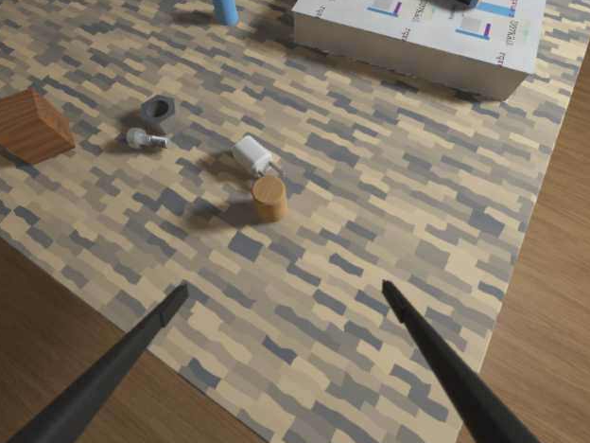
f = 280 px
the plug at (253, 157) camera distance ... 234 mm
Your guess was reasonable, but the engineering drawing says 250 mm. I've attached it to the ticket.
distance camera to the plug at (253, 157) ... 250 mm
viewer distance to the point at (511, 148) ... 276 mm
